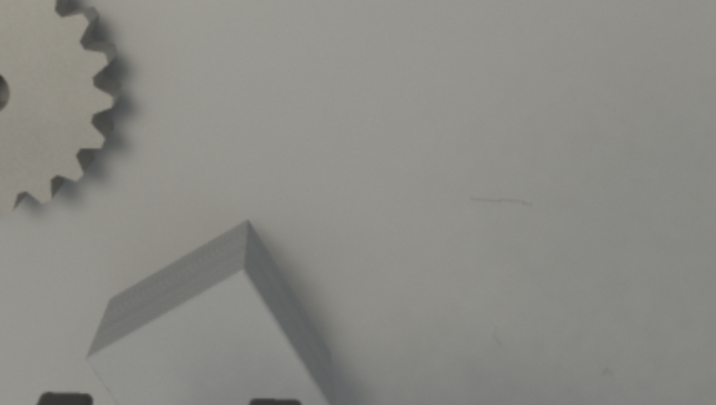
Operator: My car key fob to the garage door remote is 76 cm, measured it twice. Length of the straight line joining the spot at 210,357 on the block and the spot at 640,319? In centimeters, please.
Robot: 10.4
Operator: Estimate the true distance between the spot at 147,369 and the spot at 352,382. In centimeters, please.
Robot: 6.1
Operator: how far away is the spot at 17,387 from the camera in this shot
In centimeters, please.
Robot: 27.1
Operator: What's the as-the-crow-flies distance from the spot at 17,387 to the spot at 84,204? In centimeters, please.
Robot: 4.9
